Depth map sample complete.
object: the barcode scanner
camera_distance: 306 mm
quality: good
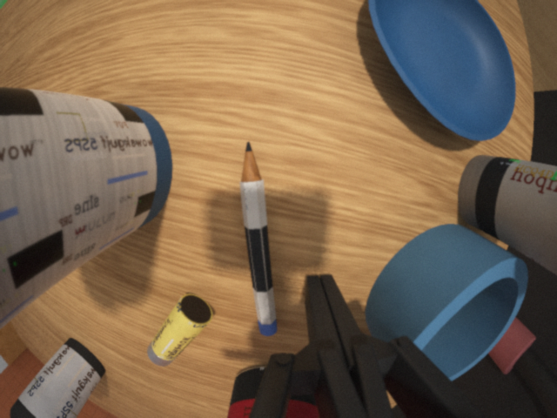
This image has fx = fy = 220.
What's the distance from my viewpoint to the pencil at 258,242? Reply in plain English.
The camera is 95 mm from the pencil at 258,242.

